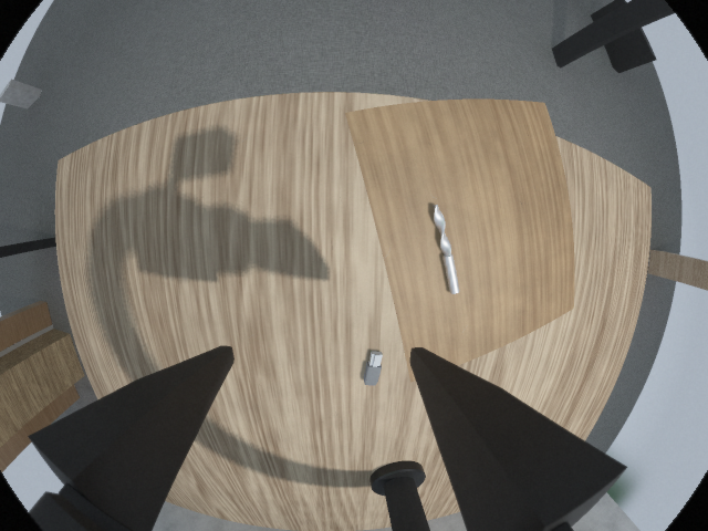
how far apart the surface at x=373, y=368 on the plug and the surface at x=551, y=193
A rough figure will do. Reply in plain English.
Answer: Taking depth into account, the surface at x=373, y=368 on the plug and the surface at x=551, y=193 are 31 centimeters apart.
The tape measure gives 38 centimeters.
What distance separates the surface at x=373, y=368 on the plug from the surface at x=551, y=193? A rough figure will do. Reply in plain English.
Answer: The segment joining the surface at x=373, y=368 on the plug and the surface at x=551, y=193 has a length of 38 centimeters.
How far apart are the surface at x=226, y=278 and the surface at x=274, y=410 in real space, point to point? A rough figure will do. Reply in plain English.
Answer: A string stretched from the surface at x=226, y=278 to the surface at x=274, y=410 would measure 21 centimeters.
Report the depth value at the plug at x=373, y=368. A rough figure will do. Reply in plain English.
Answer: Relative to the camera, the plug at x=373, y=368 sits at a depth of 31 centimeters.
